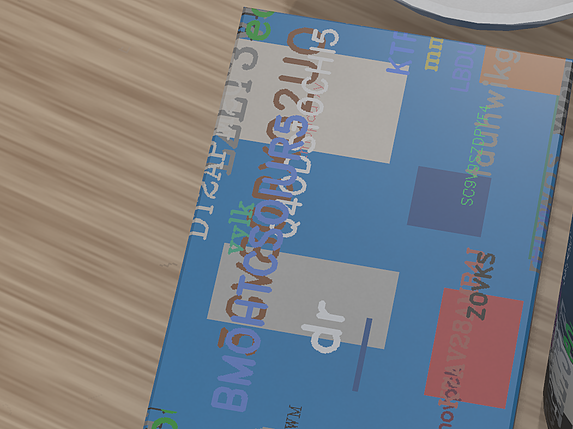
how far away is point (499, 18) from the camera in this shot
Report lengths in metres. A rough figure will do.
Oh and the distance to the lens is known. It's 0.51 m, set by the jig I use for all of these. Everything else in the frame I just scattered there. 0.51 m.
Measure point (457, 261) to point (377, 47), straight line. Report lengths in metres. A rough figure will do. 0.05 m.
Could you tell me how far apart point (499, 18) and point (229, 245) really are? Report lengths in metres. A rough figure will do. 0.07 m.
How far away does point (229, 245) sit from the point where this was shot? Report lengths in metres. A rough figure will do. 0.48 m.
